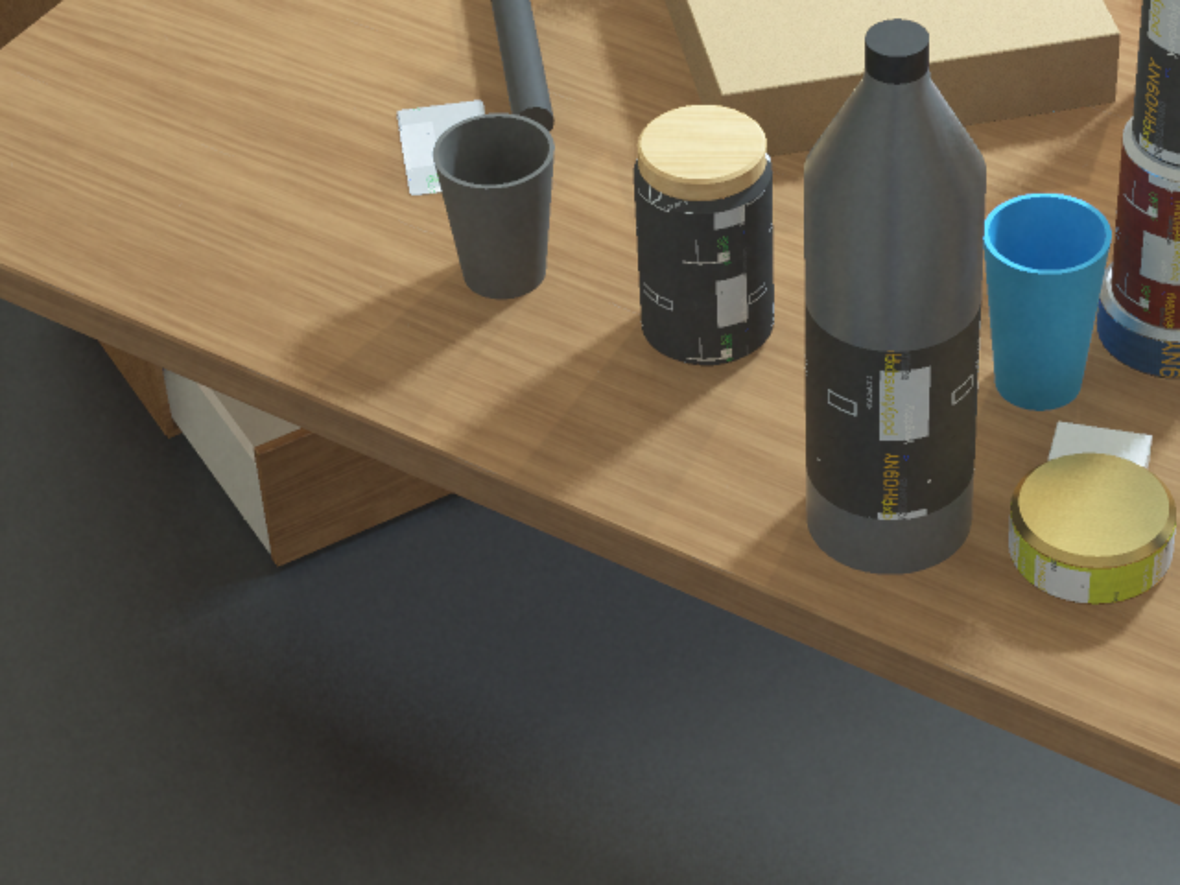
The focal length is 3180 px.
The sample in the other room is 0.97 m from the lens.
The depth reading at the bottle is 1.54 m.
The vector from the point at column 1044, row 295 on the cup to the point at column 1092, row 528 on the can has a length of 0.13 m.
